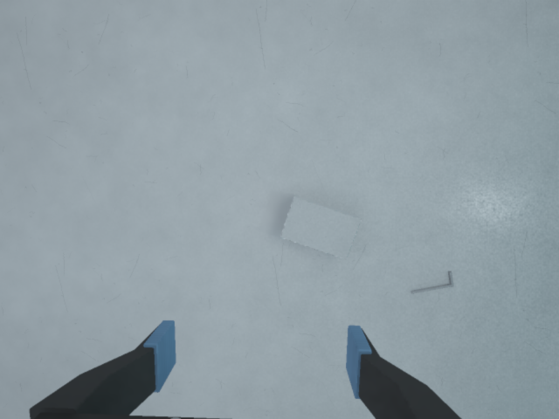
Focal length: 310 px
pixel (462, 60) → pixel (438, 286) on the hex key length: 25 centimetres
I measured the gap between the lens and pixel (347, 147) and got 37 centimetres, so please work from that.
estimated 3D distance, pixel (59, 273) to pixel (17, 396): 21 centimetres
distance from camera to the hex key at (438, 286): 38 centimetres
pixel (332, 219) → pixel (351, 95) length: 15 centimetres
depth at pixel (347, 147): 37 centimetres
